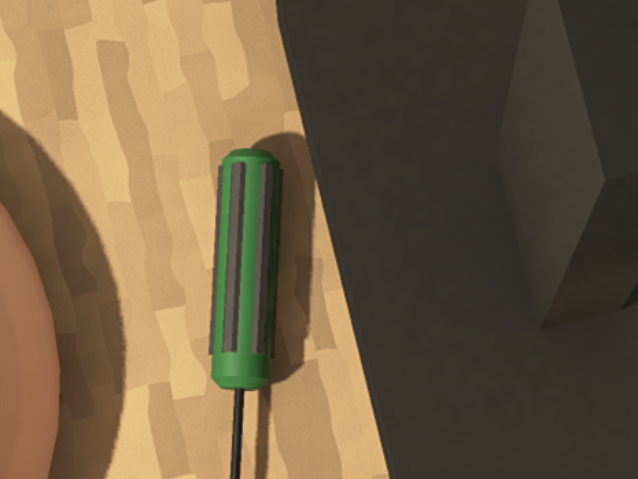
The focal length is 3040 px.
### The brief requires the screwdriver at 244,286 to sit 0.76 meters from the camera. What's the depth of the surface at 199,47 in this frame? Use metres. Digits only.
0.94

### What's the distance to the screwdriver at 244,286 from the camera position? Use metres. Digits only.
0.91

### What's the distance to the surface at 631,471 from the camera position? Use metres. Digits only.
0.908

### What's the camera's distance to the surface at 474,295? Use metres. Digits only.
0.917

